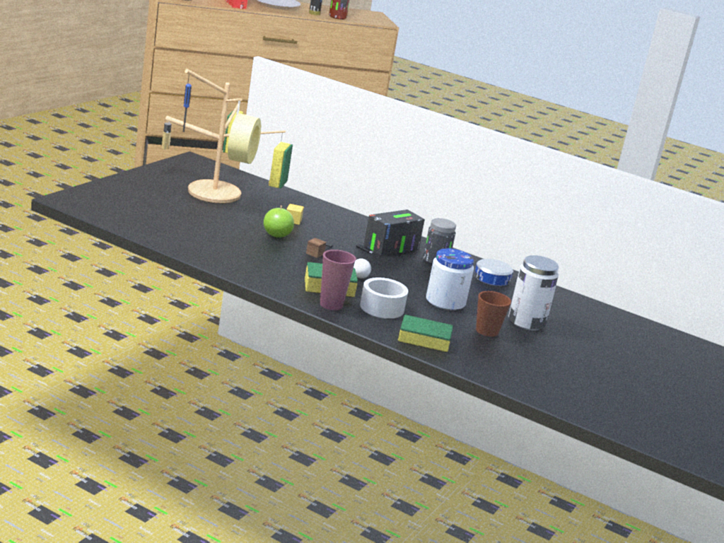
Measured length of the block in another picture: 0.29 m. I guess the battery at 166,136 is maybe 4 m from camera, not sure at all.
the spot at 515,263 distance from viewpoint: 3.06 m
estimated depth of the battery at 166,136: 2.89 m
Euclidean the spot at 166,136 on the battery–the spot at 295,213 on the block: 0.4 m
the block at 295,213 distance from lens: 2.79 m
